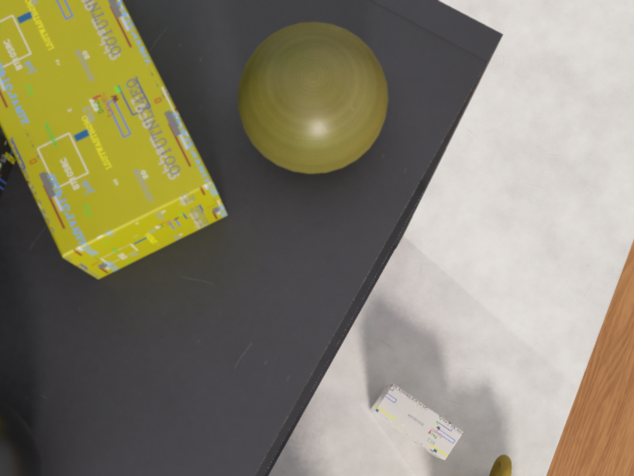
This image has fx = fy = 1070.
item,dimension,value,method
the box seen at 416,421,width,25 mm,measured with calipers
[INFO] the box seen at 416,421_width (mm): 25
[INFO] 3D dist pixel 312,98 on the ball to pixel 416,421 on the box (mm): 454
